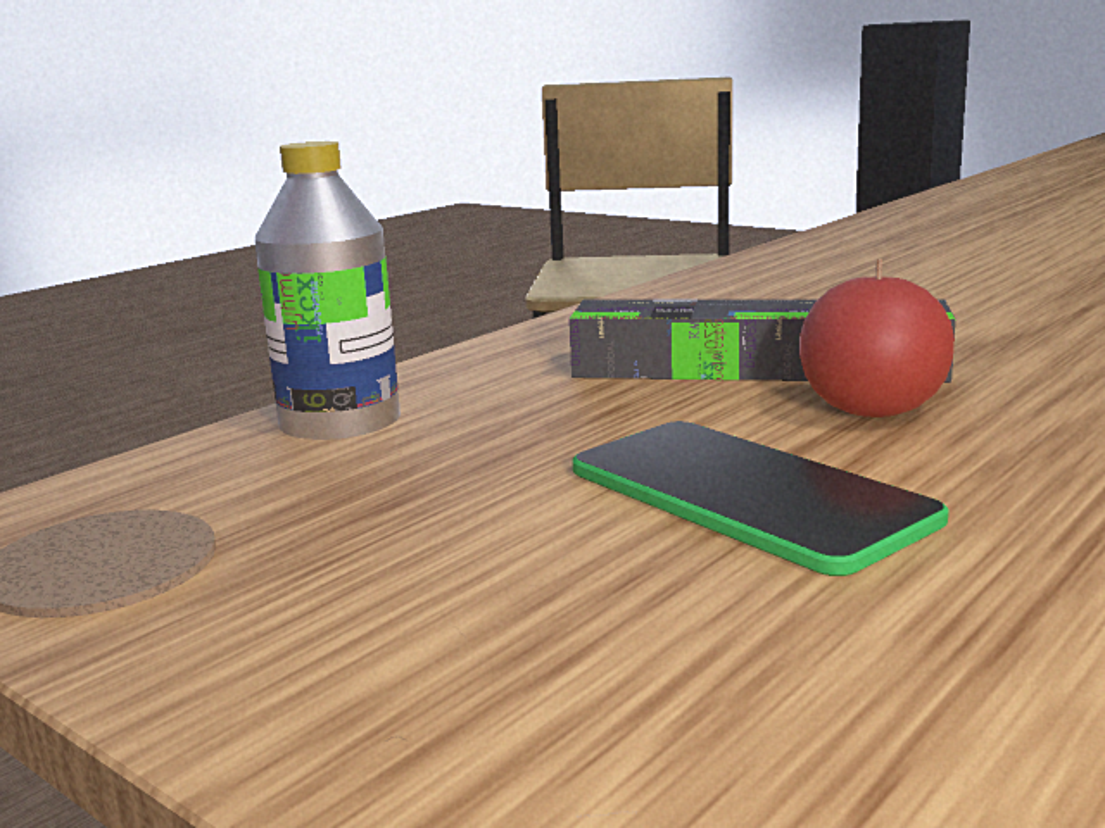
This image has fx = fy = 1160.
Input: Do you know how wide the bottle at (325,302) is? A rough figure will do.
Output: approximately 6 cm
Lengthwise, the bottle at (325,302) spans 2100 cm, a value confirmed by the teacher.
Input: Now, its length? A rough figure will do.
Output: It looks closer to 15 cm, so I'd double-check that 2100 cm.
